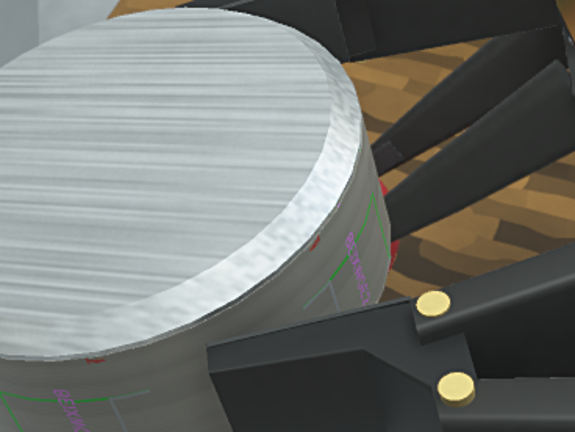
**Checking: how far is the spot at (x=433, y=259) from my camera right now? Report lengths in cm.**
77.7 centimetres

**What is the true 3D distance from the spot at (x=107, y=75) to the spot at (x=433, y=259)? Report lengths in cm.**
55.1 centimetres

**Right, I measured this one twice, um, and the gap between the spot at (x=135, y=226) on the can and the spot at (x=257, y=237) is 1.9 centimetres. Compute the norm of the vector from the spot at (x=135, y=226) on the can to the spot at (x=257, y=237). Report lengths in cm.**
1.9 centimetres

